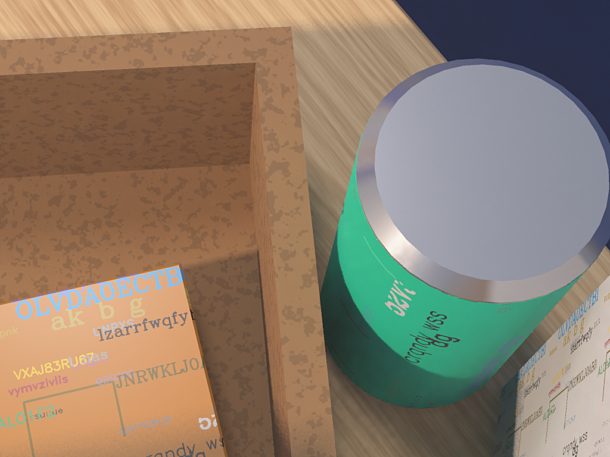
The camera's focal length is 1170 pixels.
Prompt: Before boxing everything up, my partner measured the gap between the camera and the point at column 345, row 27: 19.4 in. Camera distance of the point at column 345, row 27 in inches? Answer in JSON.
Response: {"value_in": 19.4}

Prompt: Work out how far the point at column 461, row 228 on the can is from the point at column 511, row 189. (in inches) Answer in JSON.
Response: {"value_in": 0.7}

